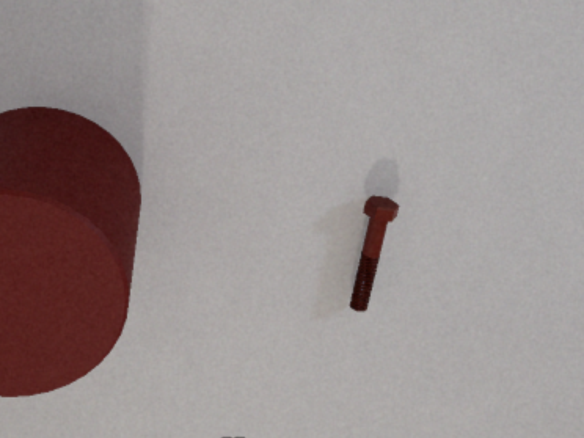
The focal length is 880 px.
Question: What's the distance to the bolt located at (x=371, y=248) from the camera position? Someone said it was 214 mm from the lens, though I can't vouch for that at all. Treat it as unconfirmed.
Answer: 271 mm

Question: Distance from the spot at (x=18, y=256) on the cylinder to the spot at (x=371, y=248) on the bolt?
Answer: 109 mm

